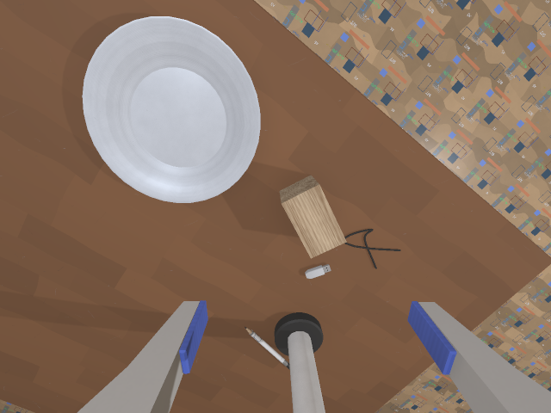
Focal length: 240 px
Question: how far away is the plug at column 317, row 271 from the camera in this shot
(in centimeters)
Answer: 40.7cm

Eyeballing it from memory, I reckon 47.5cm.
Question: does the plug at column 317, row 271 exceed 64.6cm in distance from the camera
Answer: no

